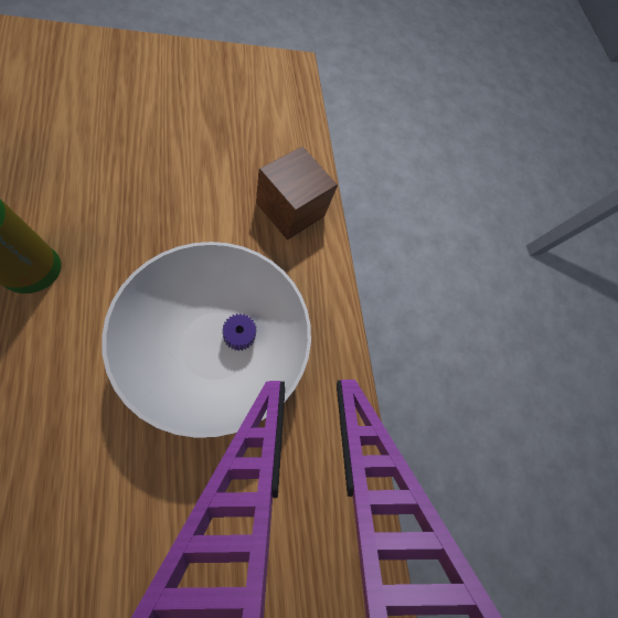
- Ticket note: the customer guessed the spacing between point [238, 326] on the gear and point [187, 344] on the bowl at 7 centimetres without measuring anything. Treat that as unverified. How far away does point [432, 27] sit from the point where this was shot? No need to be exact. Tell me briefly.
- Approximately 160 centimetres.
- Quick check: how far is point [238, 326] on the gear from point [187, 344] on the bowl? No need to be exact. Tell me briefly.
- My estimate is 5 centimetres.
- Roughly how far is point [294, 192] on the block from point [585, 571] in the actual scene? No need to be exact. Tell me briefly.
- They're about 128 centimetres apart.
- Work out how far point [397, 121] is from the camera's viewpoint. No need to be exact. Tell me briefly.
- 135 centimetres from the camera.
